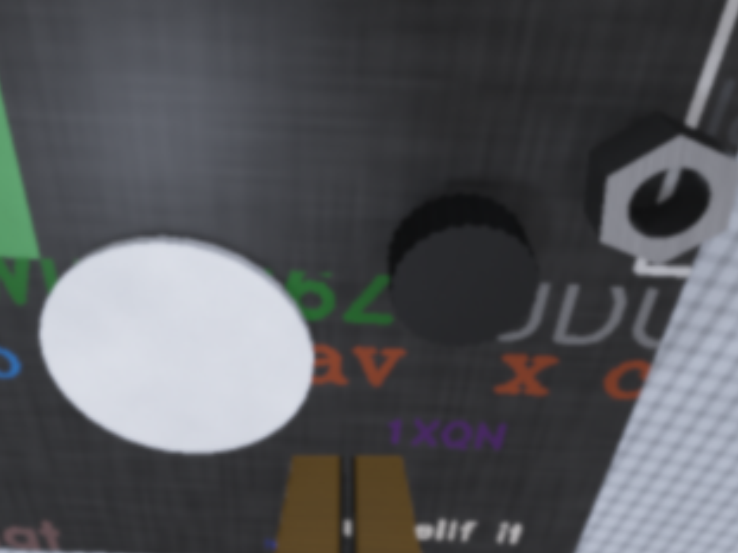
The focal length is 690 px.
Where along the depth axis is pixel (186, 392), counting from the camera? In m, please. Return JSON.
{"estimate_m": 0.233}
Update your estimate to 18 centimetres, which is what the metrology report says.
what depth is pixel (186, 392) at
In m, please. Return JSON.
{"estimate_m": 0.18}
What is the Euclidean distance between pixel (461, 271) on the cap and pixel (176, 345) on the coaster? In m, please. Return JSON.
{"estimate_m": 0.074}
